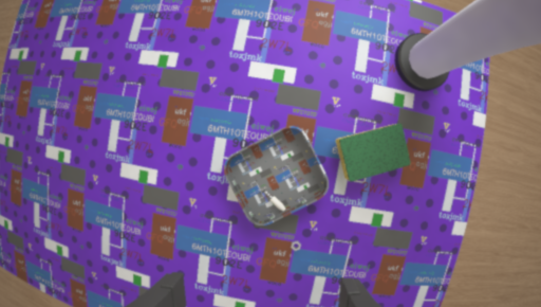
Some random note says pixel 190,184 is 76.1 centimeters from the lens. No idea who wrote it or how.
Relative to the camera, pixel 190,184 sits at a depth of 43.5 centimeters.
